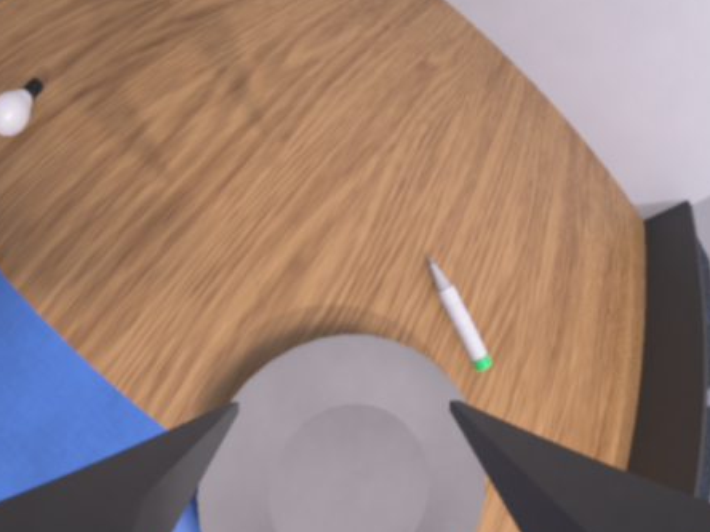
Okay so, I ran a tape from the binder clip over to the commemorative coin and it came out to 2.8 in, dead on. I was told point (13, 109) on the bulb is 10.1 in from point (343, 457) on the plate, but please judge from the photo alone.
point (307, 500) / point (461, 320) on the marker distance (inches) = 7.4
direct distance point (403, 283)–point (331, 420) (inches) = 5
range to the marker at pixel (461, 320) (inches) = 13.3
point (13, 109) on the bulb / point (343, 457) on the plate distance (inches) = 12.8
